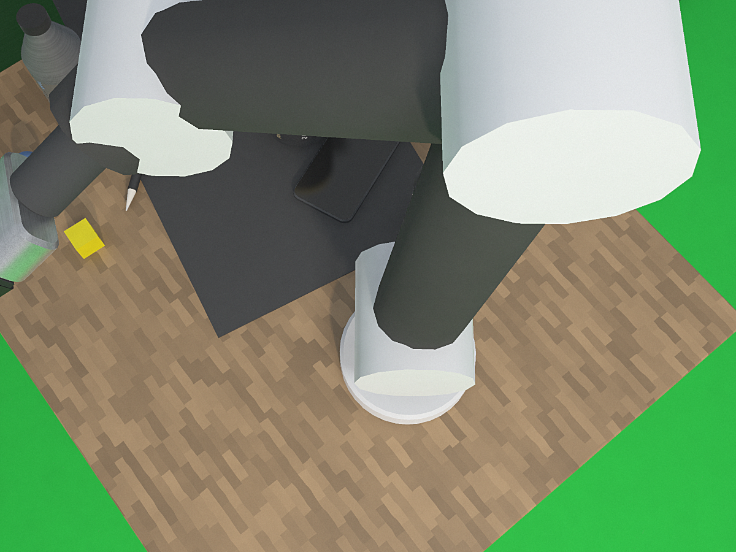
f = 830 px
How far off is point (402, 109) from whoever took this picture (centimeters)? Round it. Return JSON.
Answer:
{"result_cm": 41}
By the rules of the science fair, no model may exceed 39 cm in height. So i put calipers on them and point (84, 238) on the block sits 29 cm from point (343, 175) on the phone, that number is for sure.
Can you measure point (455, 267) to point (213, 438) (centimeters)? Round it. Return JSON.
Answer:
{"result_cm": 43}
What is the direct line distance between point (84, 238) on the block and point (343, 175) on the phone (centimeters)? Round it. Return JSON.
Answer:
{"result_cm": 29}
